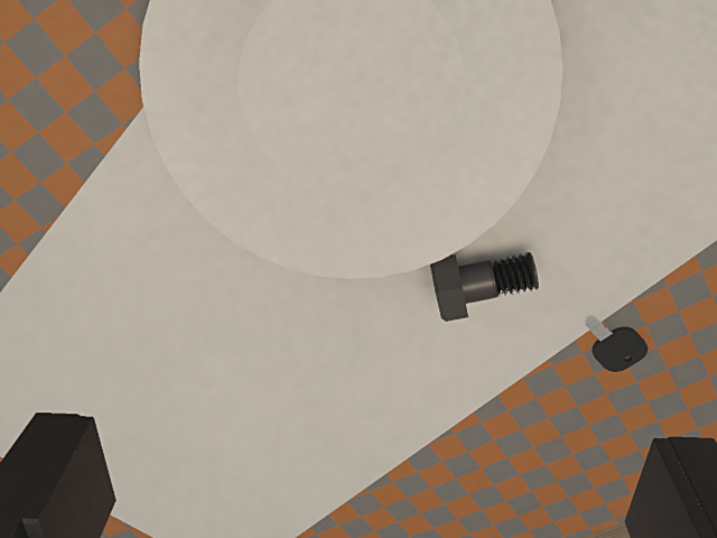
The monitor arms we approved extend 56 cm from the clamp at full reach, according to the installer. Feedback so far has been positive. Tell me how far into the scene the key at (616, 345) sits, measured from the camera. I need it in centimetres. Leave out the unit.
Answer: 36.2
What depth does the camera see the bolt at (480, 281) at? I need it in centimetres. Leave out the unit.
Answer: 31.7
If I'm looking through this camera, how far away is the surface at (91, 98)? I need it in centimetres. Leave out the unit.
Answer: 29.8
